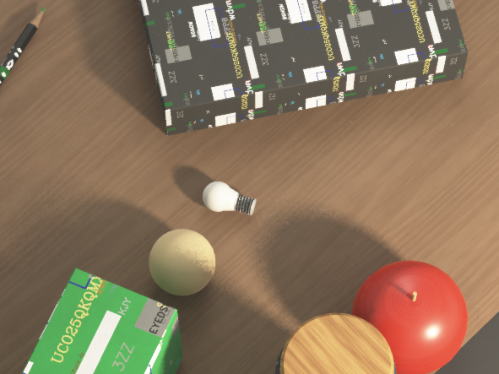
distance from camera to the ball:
44.7 in
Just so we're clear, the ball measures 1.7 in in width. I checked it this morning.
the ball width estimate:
1.7 in
